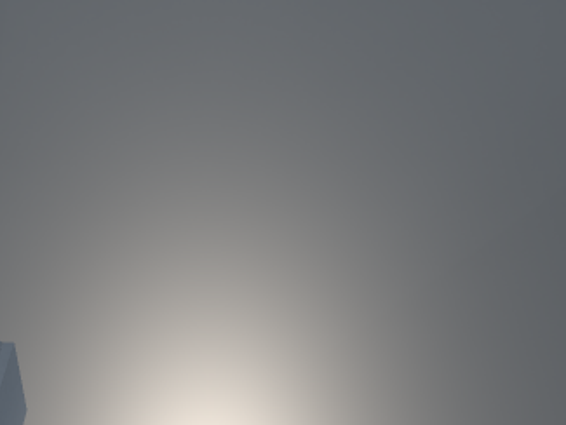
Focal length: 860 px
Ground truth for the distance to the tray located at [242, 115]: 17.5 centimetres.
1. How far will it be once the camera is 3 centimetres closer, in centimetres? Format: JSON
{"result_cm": 14.5}
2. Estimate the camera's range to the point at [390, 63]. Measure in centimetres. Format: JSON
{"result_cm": 17.1}
